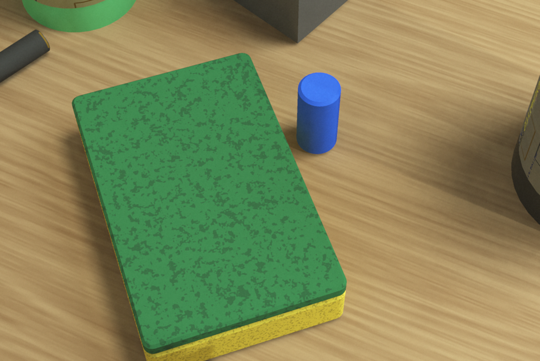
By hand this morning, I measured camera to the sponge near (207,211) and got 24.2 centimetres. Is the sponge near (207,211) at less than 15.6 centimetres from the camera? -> no
